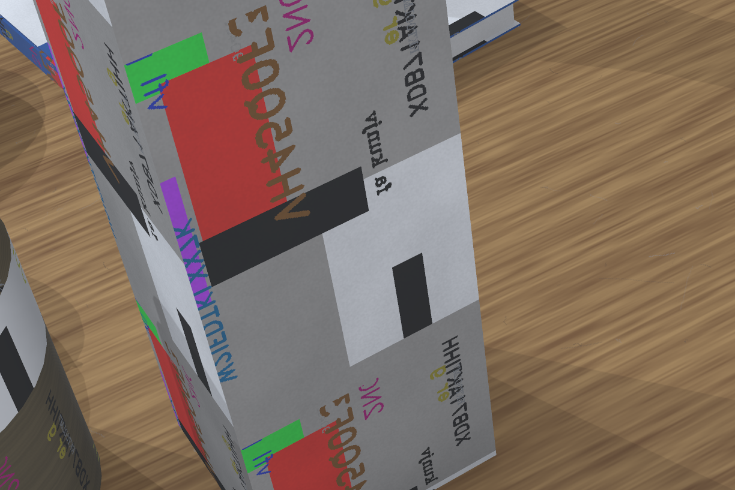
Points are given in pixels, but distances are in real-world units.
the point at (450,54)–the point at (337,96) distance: 2.9 centimeters
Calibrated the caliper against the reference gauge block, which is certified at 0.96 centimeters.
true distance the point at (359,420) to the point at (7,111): 27.5 centimeters
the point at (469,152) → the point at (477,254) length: 5.6 centimeters
